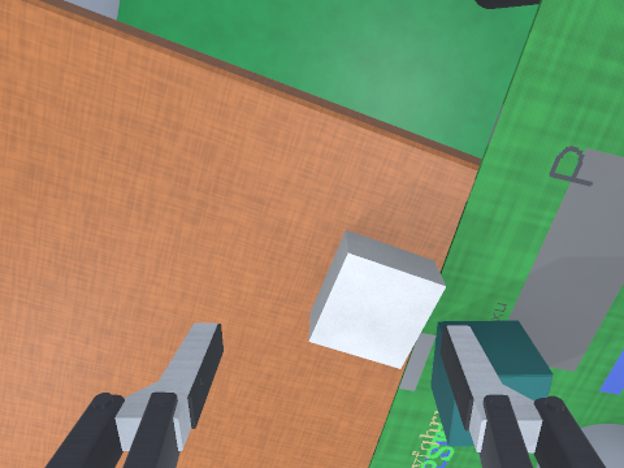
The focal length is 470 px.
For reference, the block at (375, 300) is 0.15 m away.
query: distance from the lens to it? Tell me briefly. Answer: From what you told me, 0.15 m.
